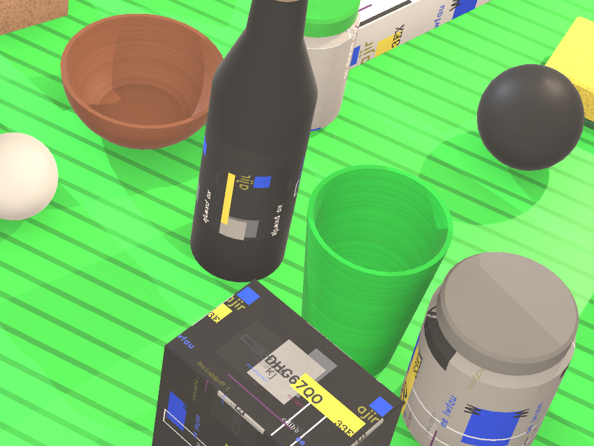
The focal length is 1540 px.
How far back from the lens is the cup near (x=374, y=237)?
Approx. 90.8cm.

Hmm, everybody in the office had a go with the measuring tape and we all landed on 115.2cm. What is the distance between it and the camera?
115.2cm.

